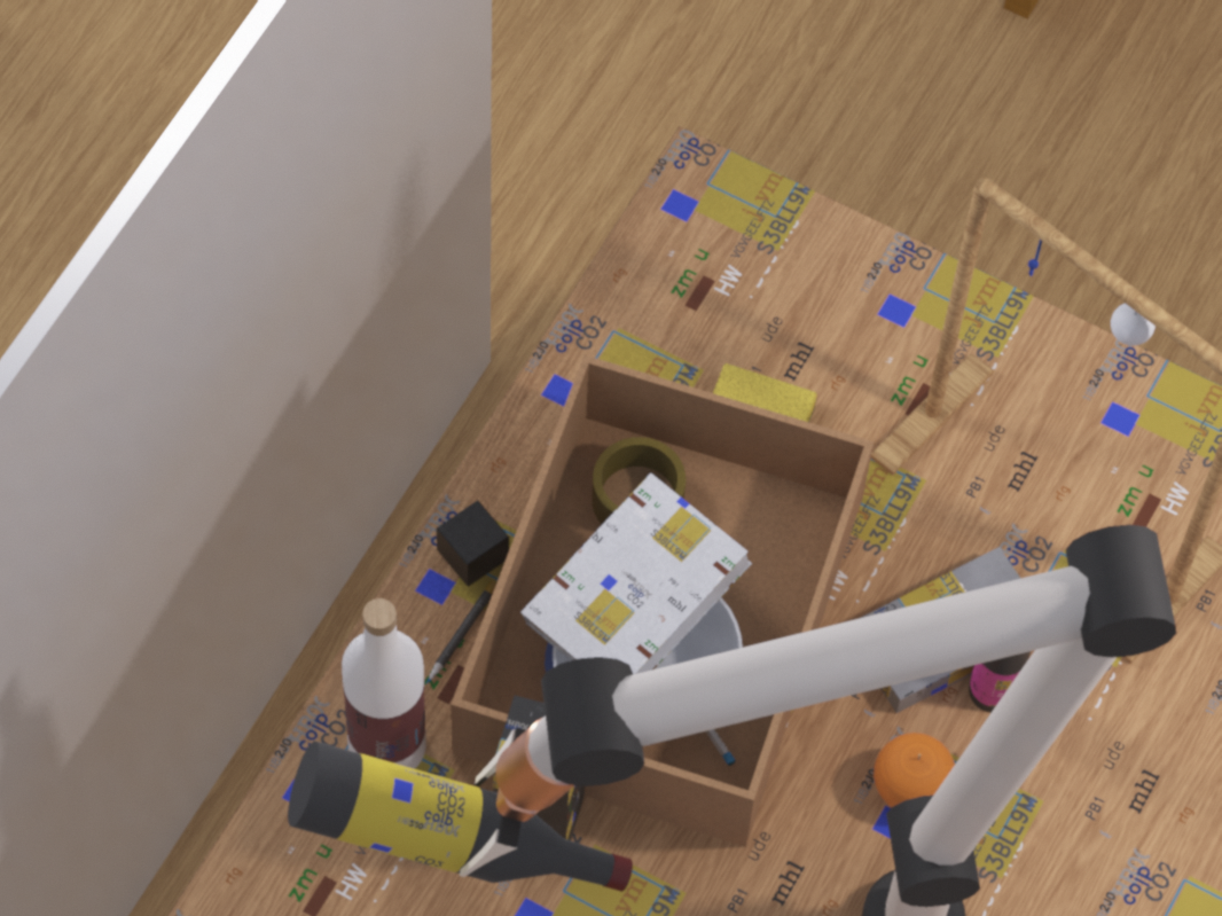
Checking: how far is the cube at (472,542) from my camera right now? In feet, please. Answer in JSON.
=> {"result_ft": 12.1}
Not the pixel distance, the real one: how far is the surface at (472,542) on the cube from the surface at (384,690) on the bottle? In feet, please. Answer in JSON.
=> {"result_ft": 0.9}
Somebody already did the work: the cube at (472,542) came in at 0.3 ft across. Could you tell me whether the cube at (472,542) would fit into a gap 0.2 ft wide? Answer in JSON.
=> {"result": false}
